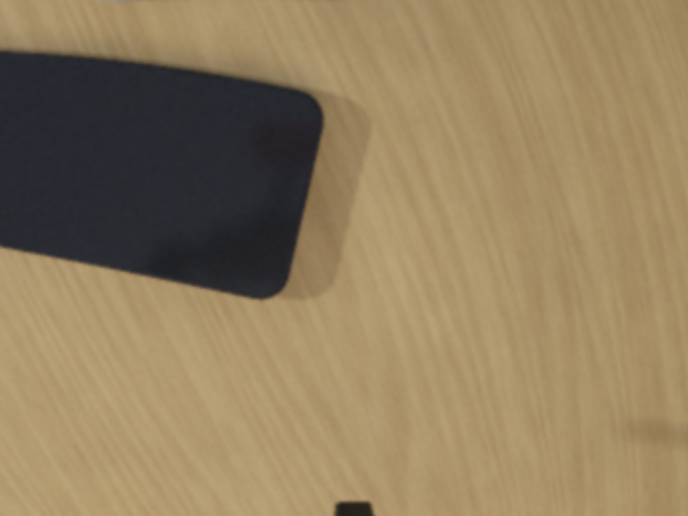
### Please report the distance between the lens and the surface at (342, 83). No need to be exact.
Approximately 17 cm.

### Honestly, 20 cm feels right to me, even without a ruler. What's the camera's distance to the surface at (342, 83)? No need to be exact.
Approximately 17 cm.

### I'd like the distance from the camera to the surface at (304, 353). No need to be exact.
Approximately 19 cm.

